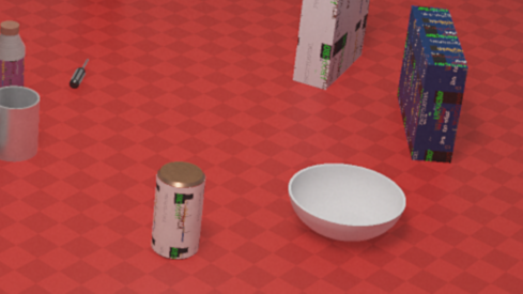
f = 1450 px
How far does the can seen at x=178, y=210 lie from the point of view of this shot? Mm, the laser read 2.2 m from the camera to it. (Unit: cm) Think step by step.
Distance from the camera = 220.0 cm (as stated)
So the depth is 220.0 cm.
